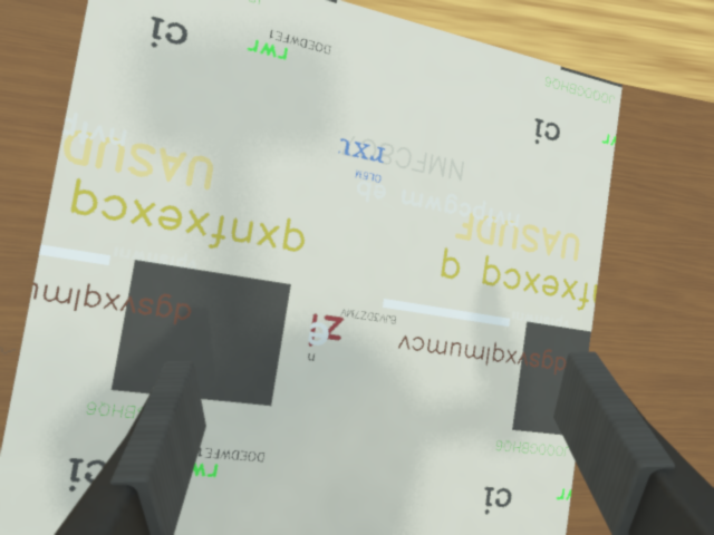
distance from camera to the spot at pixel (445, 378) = 20.4 cm.
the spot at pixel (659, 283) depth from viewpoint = 23 cm.
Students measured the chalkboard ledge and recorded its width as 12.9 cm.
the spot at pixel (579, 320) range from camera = 21.9 cm.
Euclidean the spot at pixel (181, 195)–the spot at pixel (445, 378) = 11.9 cm.
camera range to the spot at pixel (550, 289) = 21.6 cm.
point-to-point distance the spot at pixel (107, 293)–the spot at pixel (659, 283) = 22.3 cm.
